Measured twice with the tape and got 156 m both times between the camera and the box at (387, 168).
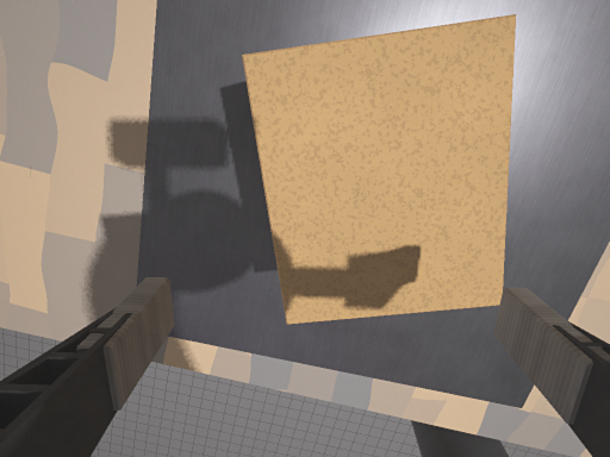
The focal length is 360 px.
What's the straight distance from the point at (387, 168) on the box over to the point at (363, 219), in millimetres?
25 millimeters

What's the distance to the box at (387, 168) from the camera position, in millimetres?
It looks closer to 156 millimeters, so I'd double-check that 156 m.

